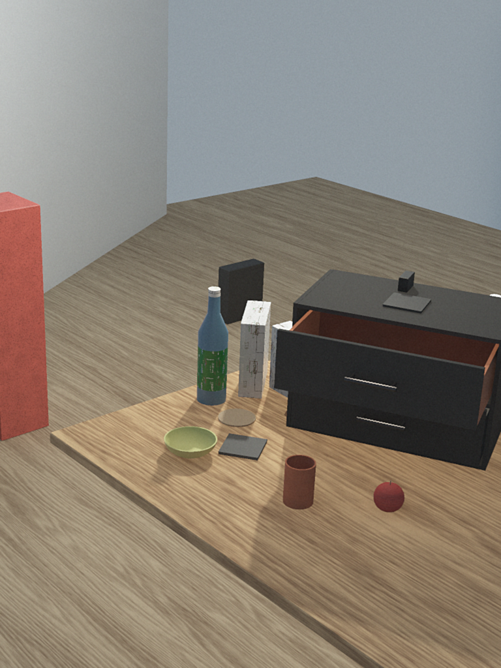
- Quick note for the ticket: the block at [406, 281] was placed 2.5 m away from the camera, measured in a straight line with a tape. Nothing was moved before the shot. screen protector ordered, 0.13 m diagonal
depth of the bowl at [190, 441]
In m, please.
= 2.4
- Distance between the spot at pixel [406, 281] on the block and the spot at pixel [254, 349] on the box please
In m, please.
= 0.4
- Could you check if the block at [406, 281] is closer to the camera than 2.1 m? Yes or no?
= No
